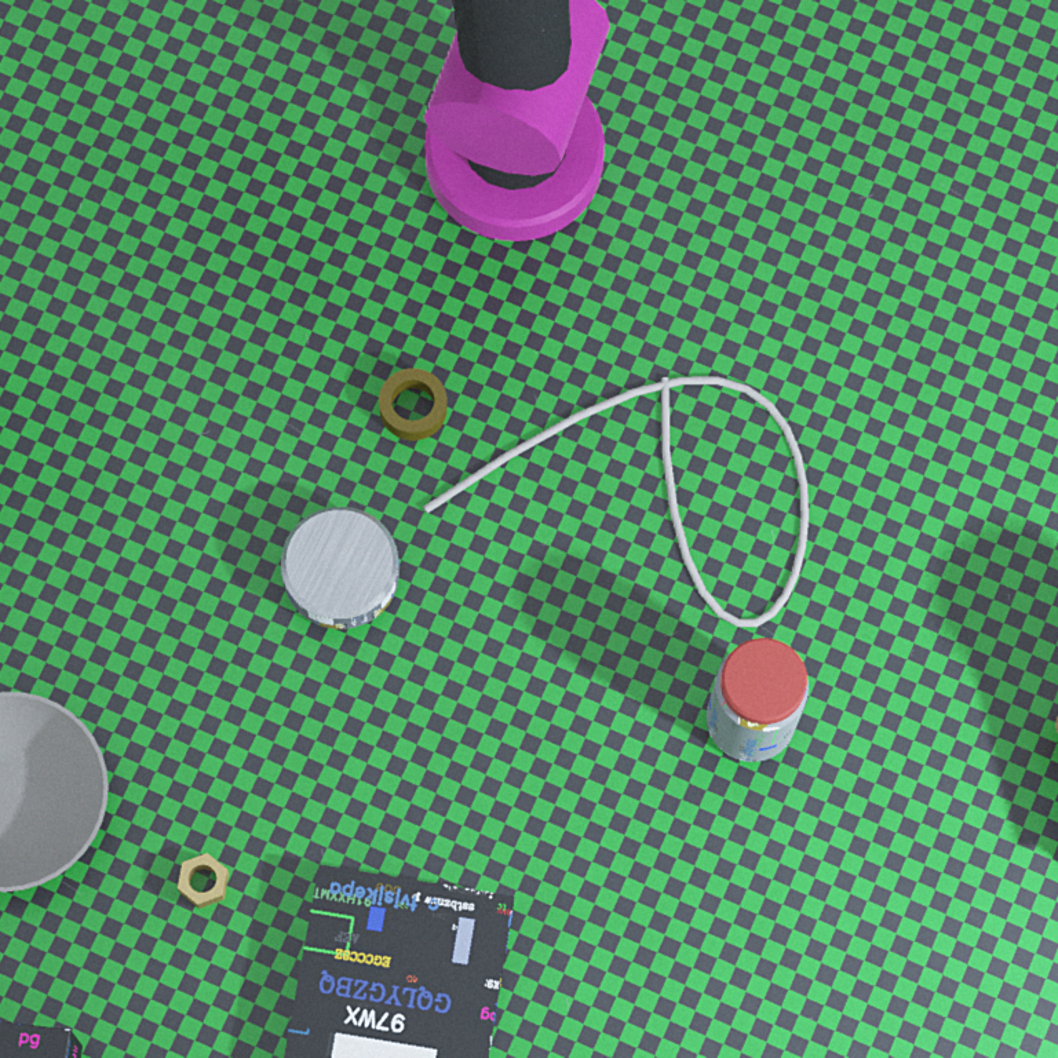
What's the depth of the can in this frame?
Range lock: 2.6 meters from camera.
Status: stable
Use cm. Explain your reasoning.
Depth = 260.0 cm (given)
There's nothing to calculate: the depth is 260.0 cm.
